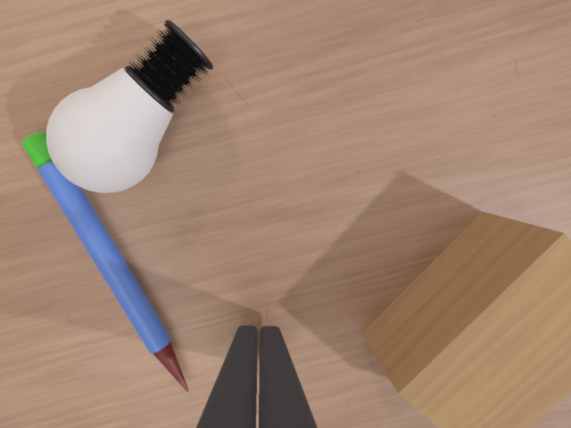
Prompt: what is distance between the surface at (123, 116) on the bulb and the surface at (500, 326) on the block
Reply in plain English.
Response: Measured point to point, the surface at (123, 116) on the bulb and the surface at (500, 326) on the block are 10.7 cm apart.

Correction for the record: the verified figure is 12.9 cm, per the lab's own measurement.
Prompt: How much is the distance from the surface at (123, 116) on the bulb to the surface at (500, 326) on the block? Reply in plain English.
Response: In the real scene, the surface at (123, 116) on the bulb and the surface at (500, 326) on the block are separated by 12.9 cm, point to point.

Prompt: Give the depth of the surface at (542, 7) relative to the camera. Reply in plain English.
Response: The distance from the camera to the surface at (542, 7) is 14.5 cm.

